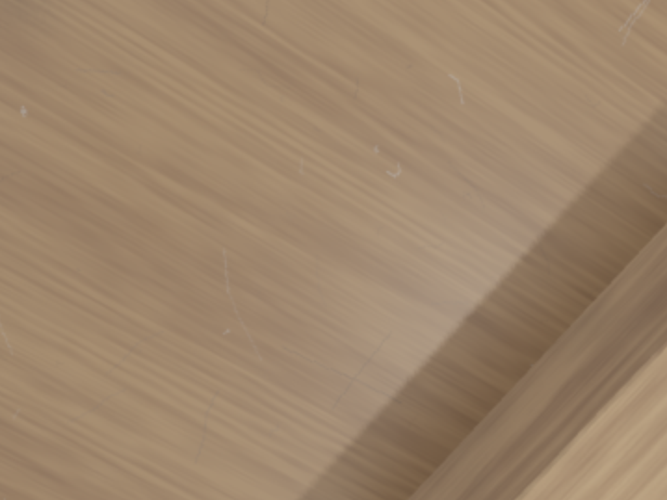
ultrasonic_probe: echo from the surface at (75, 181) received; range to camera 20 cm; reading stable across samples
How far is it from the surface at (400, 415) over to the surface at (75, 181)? 10.2 cm
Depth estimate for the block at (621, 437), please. 18.5 cm
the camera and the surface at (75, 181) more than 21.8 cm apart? no
